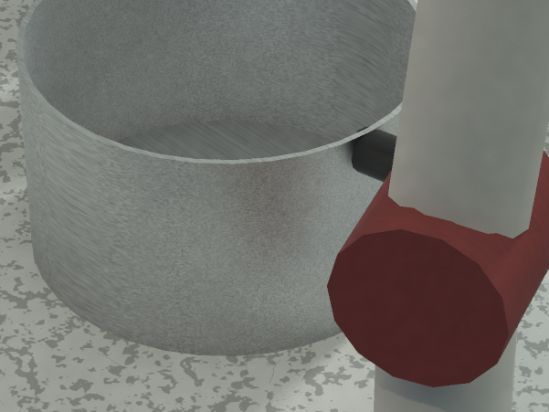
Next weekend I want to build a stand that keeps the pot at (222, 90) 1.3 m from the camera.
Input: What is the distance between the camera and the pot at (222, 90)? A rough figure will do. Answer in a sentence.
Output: The pot at (222, 90) sits 1.6 m from the camera.
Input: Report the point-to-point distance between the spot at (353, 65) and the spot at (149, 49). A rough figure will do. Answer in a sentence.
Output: The vector from the spot at (353, 65) to the spot at (149, 49) has a length of 0.1 m.
